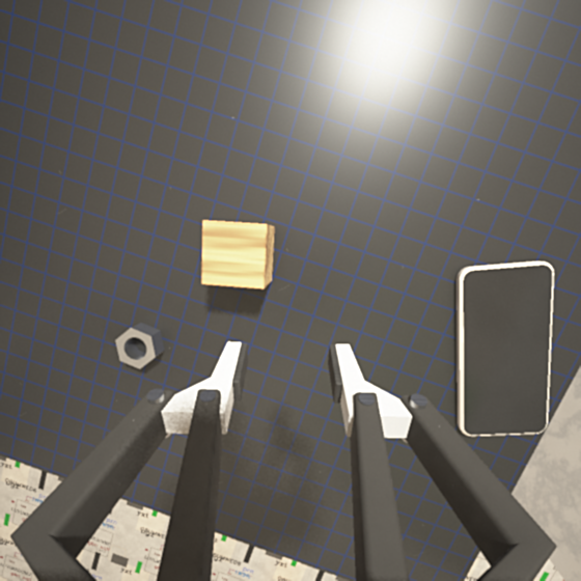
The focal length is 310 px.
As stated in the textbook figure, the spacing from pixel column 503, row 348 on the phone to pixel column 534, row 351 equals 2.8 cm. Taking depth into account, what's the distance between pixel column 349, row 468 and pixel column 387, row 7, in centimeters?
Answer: 43.4
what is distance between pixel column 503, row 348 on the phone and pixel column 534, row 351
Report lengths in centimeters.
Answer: 2.8
